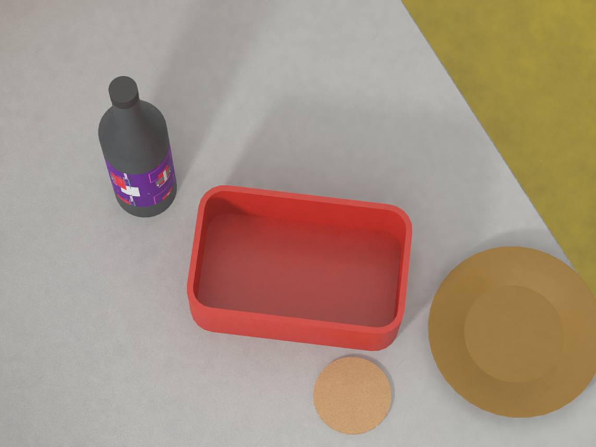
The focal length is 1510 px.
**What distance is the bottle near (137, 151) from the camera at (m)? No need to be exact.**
1.6 meters

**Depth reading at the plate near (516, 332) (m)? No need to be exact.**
1.8 meters

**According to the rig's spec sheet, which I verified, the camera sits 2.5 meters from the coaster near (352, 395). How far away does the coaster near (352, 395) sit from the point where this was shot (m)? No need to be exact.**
2.5 meters

